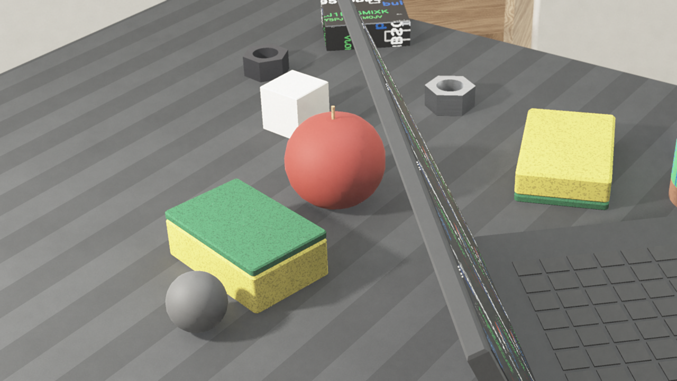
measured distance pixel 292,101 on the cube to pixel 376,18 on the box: 21.1 cm
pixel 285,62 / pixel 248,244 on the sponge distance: 34.2 cm
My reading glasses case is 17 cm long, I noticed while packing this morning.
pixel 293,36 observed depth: 108.5 cm
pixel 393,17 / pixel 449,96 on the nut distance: 16.7 cm
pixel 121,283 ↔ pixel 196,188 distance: 13 cm
